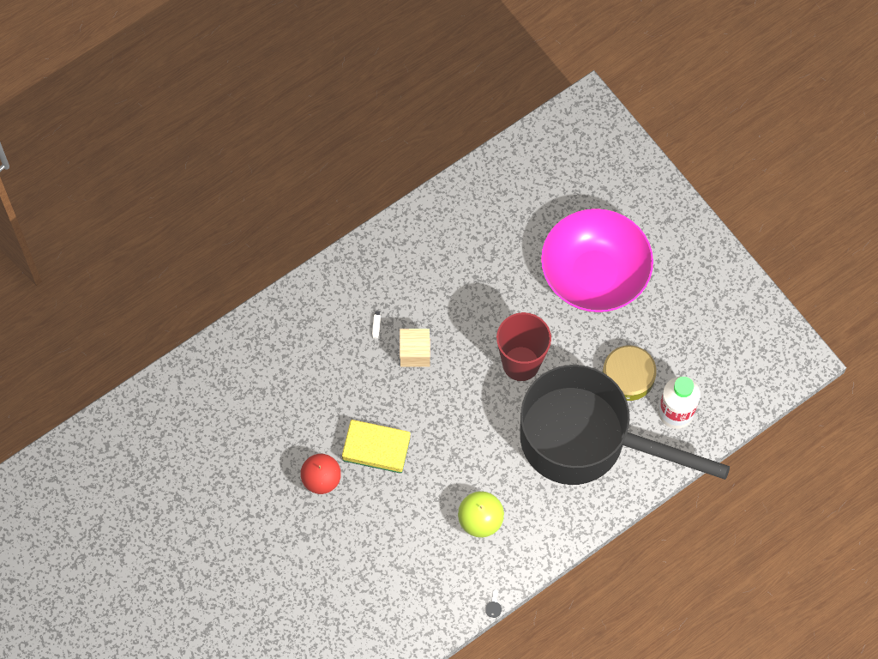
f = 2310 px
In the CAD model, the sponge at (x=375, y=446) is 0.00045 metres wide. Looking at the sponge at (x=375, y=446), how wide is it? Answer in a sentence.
About 0.07 metres, going by the photo. Is 0.00045 metres a typo?
